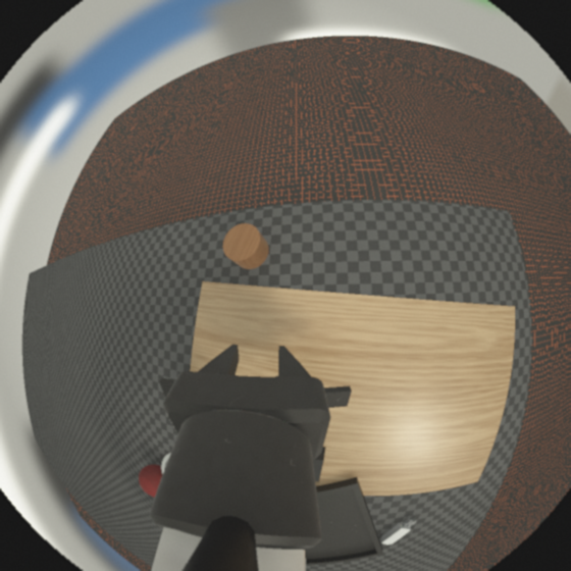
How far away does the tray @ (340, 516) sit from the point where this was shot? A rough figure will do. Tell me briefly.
The tray @ (340, 516) sits about 15 cm away.
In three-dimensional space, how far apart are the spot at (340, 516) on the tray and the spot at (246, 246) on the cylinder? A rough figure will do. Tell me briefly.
Around 35 cm, point to point.
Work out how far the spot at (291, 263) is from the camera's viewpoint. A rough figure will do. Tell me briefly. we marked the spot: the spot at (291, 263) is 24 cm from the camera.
I'll go with the given 24 cm.
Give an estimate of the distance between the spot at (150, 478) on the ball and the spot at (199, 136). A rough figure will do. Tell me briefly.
It comes to 215 cm.
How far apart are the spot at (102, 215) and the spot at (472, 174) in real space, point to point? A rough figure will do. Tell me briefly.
It comes to 325 cm.
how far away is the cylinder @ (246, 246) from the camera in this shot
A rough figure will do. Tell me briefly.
The depth is 22 cm.
